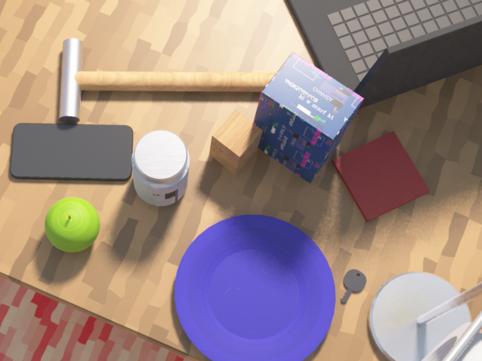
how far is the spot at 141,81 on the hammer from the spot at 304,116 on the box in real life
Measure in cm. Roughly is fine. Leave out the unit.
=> 25
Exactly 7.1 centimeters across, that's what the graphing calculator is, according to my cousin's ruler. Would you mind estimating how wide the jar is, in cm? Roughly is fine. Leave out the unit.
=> 7
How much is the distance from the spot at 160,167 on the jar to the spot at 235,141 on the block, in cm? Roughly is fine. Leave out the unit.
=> 11
